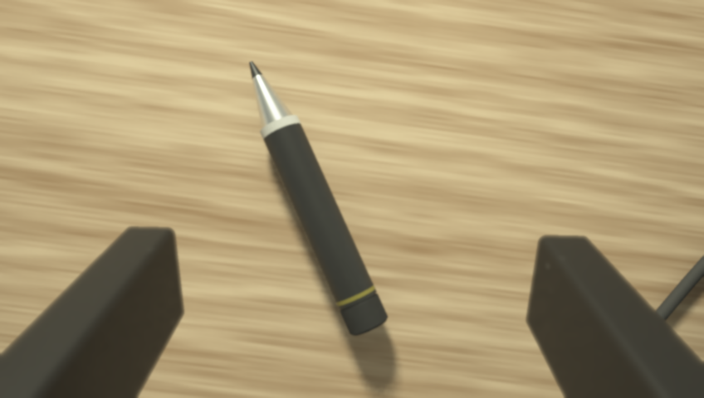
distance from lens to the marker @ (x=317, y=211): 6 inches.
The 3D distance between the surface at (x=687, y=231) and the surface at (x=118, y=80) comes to 7 inches.
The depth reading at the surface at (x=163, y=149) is 6 inches.
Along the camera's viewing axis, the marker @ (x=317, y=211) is 6 inches out.
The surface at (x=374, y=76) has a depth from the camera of 7 inches.
